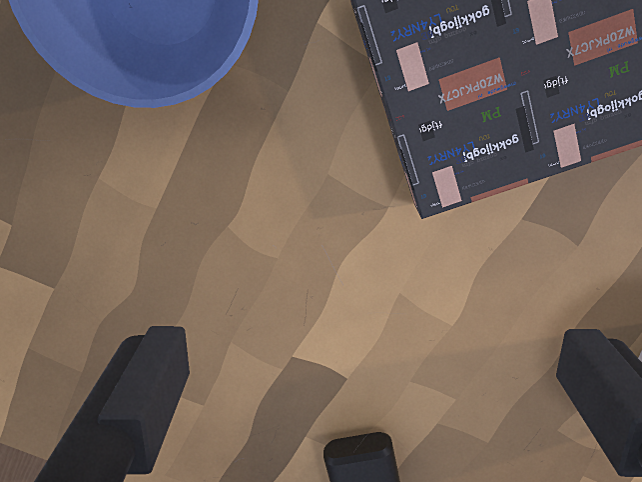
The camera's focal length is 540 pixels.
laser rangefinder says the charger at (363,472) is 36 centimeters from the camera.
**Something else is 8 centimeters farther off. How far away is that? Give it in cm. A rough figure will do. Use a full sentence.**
That would be 44 centimeters.

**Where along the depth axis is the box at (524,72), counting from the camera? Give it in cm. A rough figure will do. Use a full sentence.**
The scene depth at the box at (524,72) is 26 centimeters.

